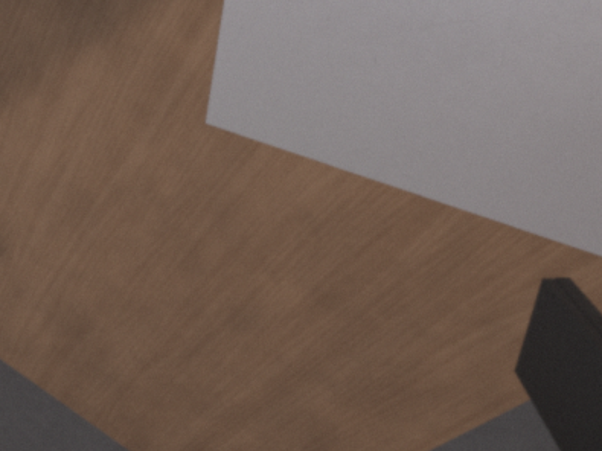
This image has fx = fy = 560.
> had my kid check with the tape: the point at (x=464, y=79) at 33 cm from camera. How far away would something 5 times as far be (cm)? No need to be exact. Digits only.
165
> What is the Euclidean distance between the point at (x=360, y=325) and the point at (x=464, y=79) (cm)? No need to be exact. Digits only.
21
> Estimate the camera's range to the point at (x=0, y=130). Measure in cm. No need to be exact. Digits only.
44
